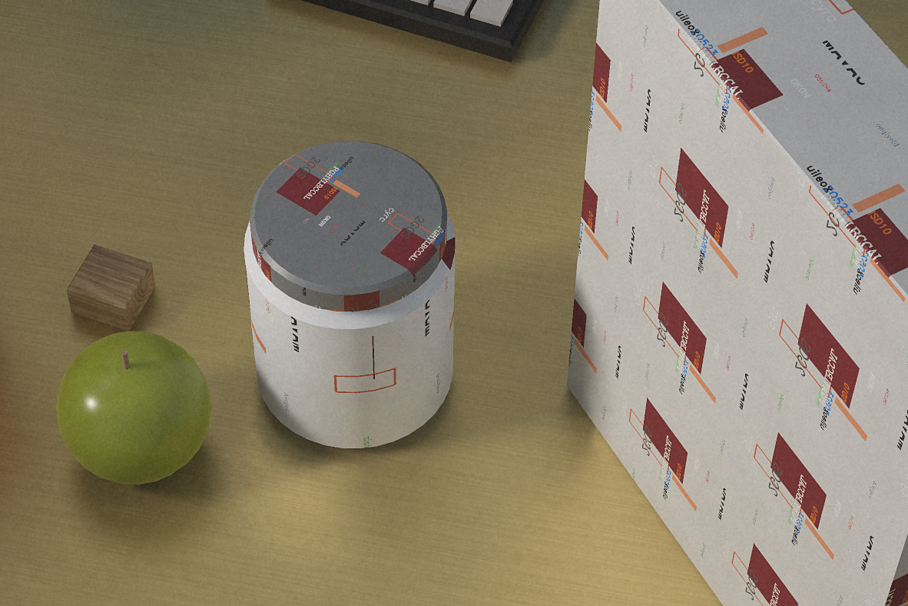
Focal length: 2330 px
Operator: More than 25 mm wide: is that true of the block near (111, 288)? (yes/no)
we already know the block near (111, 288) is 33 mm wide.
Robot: yes
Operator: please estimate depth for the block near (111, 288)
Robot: The camera is 1018 mm from the block near (111, 288).
